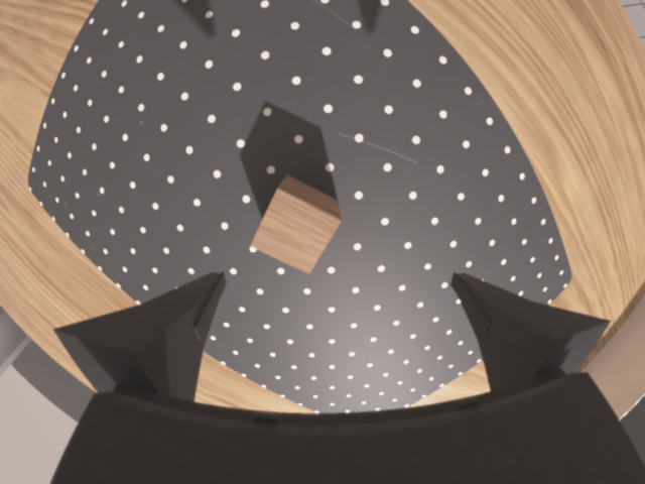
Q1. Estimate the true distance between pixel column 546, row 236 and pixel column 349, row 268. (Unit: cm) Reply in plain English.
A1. The direct distance between pixel column 546, row 236 and pixel column 349, row 268 works out to 17.9 centimetres.

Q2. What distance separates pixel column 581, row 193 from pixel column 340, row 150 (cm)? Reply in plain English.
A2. The 3D distance between pixel column 581, row 193 and pixel column 340, row 150 comes to 22.3 centimetres.

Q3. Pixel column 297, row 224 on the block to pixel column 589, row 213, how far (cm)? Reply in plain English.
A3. The direct distance between pixel column 297, row 224 on the block and pixel column 589, row 213 works out to 27.2 centimetres.

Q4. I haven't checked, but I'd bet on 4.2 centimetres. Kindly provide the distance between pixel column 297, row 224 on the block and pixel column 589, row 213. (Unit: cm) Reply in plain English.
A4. In the real scene, pixel column 297, row 224 on the block and pixel column 589, row 213 are separated by 27.2 centimetres, point to point.

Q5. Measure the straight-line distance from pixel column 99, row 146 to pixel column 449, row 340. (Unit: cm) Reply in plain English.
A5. From pixel column 99, row 146 to pixel column 449, row 340 it is 34.3 centimetres.

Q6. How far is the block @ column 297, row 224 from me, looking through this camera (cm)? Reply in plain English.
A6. The depth of the block @ column 297, row 224 is 13.7 centimetres.

